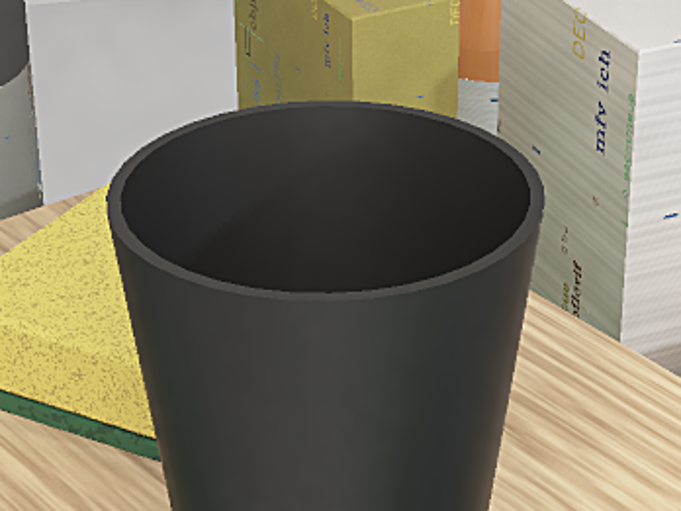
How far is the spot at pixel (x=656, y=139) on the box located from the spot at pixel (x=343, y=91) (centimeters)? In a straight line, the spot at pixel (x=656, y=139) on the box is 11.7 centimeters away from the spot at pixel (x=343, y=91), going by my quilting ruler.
11.7
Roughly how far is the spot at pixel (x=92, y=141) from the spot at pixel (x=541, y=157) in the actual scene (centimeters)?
265.8
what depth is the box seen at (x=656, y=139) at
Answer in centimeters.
77.4
